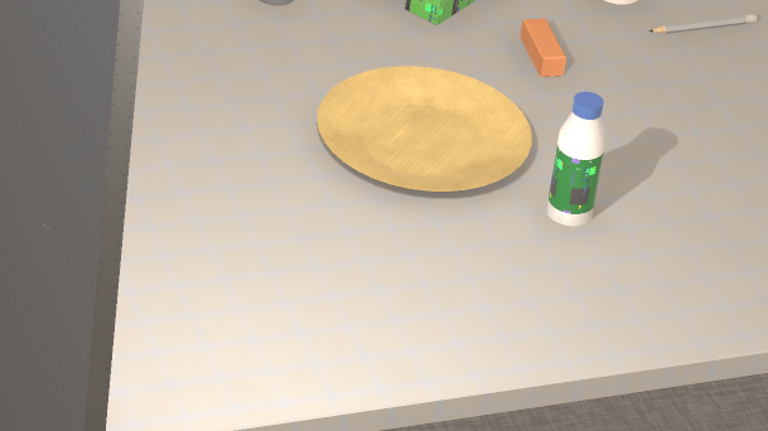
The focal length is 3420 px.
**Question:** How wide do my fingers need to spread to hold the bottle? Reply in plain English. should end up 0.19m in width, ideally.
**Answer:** Probably around 0.05m.

